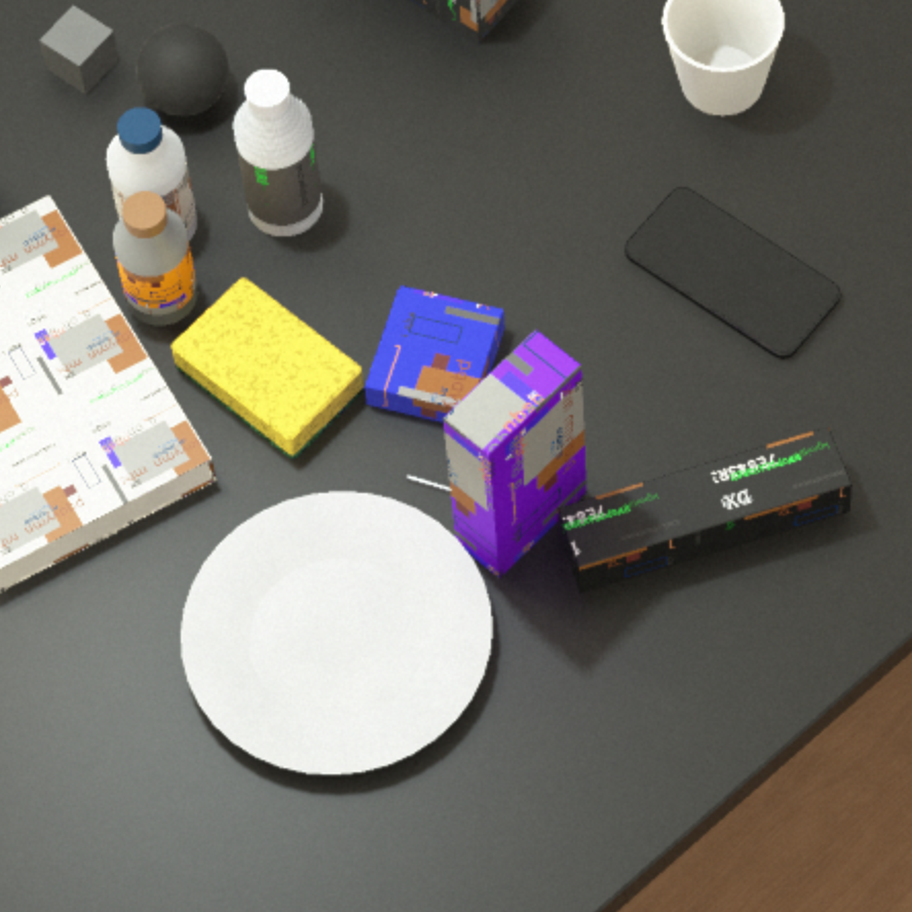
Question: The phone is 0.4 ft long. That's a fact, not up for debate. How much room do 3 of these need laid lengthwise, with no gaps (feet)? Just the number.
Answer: 1.2

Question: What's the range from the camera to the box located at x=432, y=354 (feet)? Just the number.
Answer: 8

